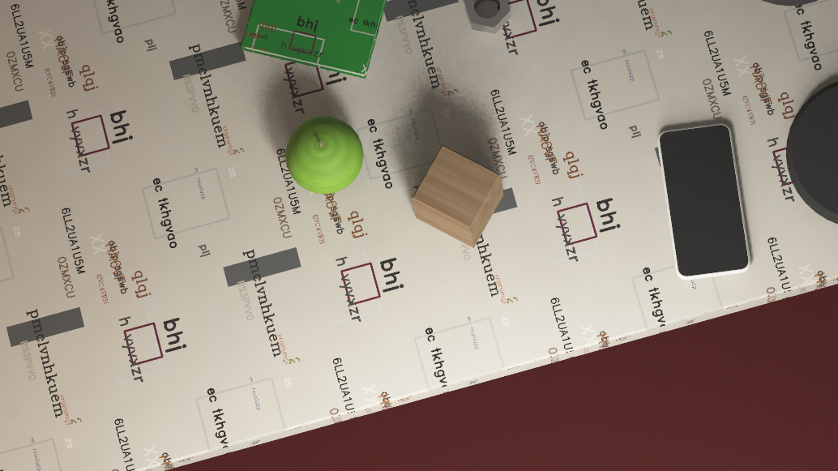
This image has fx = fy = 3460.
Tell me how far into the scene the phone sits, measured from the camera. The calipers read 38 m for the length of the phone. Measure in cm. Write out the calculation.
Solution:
38 m can't be right, so I'll go by the picture.
Actual size ≈ 14.2 cm
Endpoints: (693, 127), (714, 275)
Size in pixels = √((714 - 693)² + (275 - 127)²) = 149 px
Depth = focal length × actual size / size in pixels = 3460 × 14.2 / 149 = 329.7 cm
